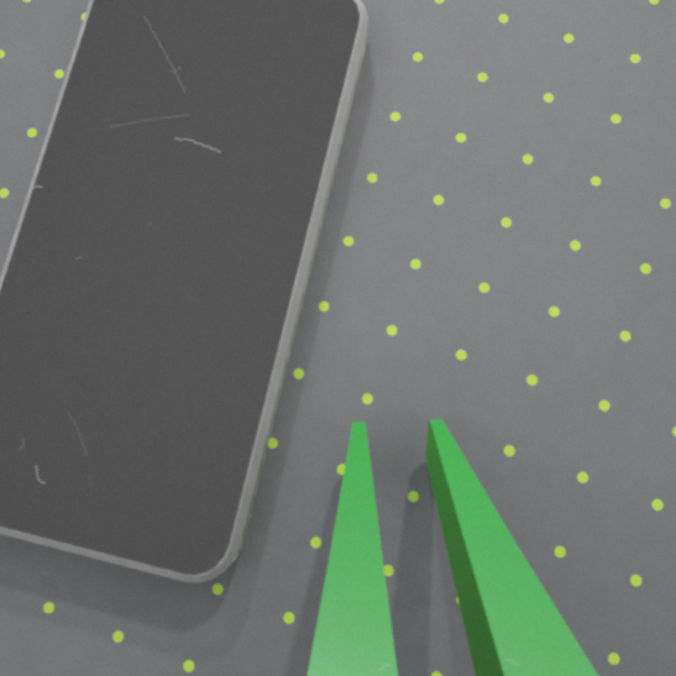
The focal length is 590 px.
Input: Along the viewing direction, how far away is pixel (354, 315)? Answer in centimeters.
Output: approximately 13.8cm
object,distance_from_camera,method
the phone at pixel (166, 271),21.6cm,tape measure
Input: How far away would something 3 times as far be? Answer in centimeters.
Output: 64.8cm
